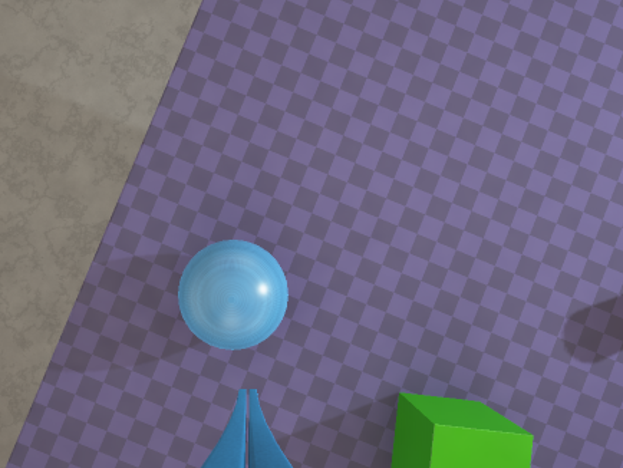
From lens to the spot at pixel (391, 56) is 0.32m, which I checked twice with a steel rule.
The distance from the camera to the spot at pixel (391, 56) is 0.32m.
